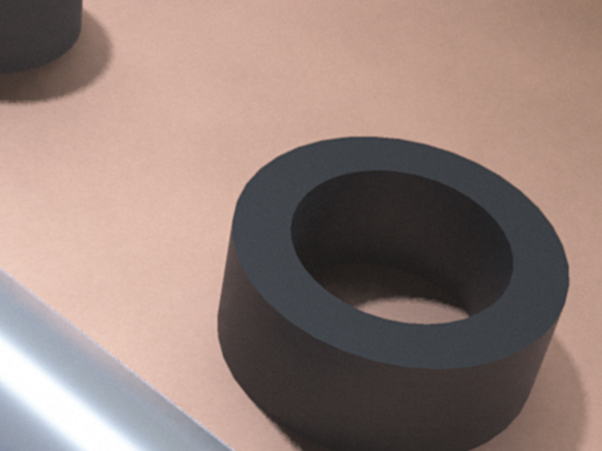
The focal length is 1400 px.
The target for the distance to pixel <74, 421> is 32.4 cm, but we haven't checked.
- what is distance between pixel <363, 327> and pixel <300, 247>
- 3 cm.
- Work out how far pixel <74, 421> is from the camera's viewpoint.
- 15.4 cm.
